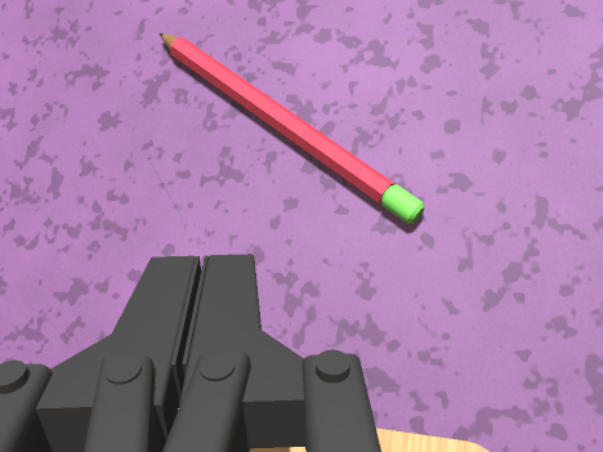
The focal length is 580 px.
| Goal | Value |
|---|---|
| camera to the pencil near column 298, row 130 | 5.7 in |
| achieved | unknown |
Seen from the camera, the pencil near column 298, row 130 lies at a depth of 6.6 in.
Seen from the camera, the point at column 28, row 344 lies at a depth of 6.9 in.
